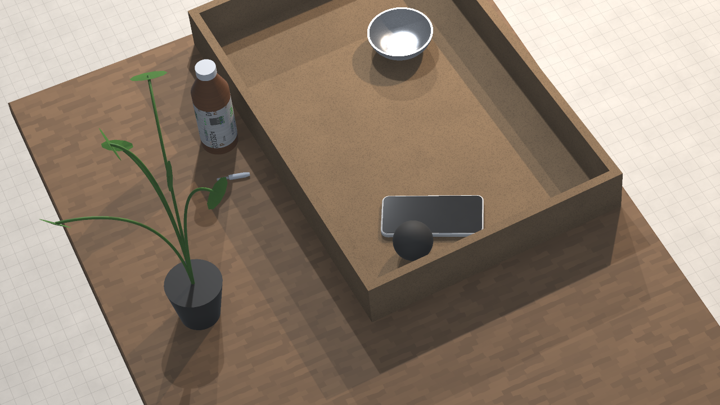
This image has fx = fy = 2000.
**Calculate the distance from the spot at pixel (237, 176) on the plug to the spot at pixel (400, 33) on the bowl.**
~0.36 m

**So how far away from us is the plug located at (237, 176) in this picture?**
~2.92 m

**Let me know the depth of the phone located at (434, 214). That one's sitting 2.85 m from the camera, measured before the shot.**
2.85 m

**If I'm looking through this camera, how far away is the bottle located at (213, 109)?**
~2.88 m

